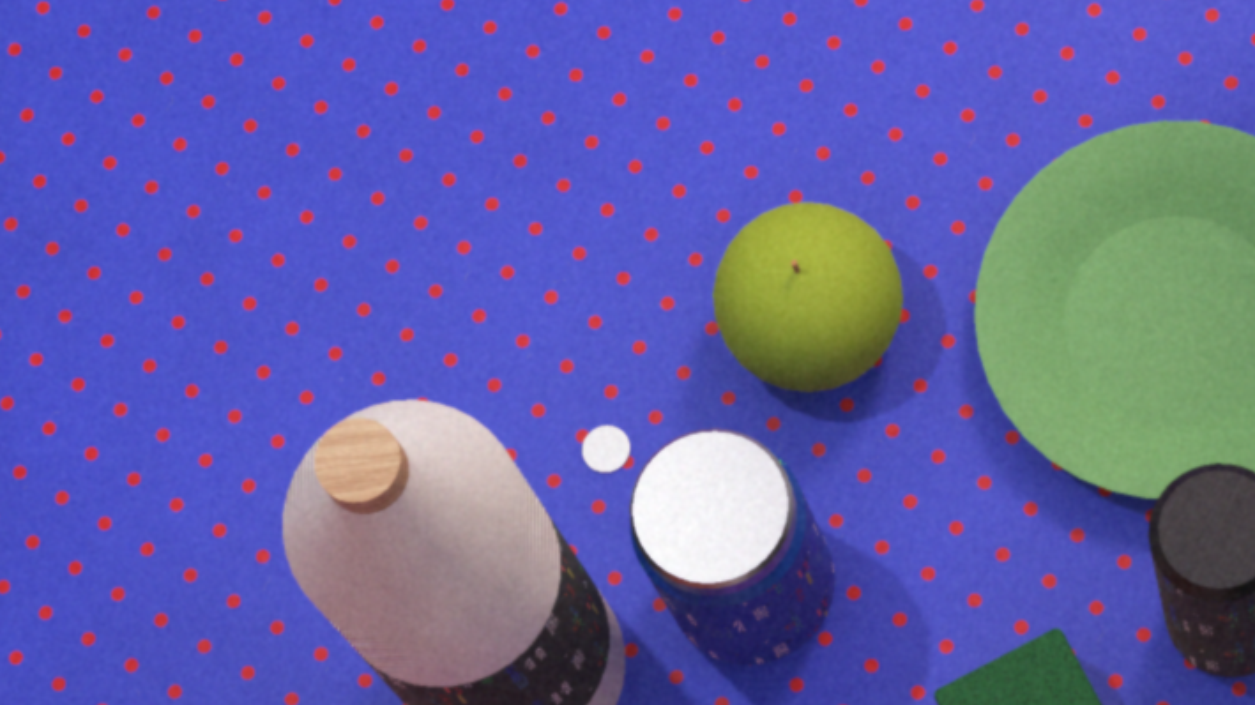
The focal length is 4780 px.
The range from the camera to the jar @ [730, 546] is 1.8 m.
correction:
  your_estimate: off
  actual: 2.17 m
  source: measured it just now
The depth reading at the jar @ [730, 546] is 2.17 m.
